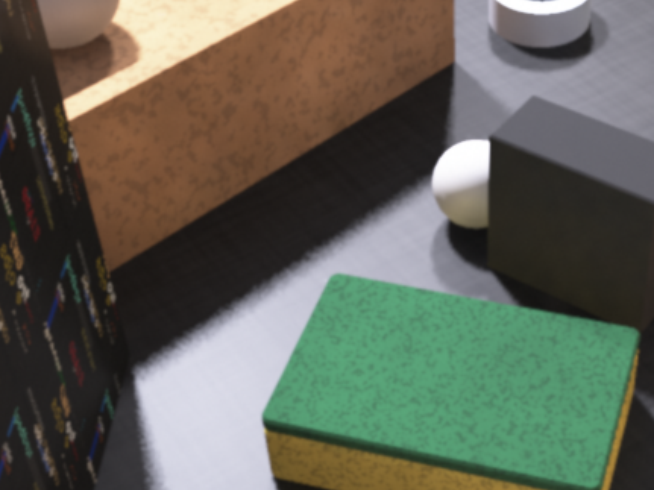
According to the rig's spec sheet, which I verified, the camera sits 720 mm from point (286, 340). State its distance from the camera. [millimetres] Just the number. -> 720
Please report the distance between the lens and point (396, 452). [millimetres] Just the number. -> 605
